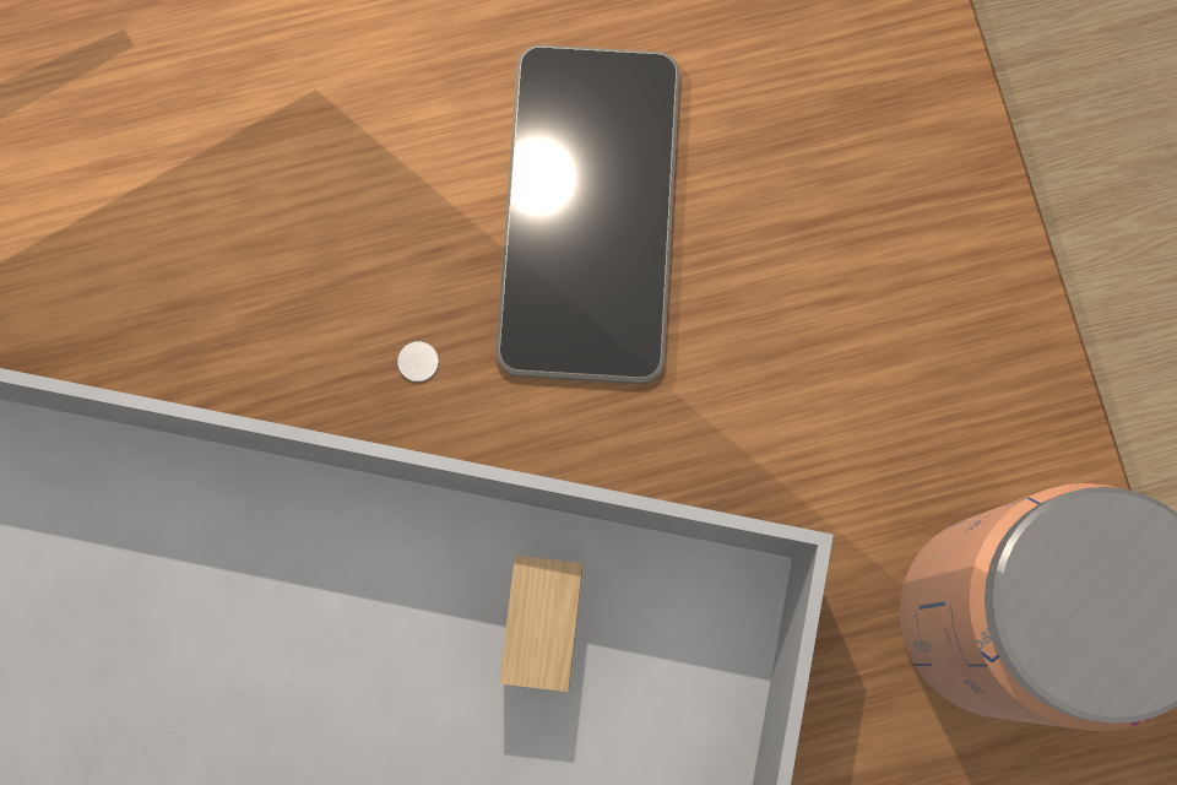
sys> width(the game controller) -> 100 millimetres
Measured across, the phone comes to 74 millimetres.
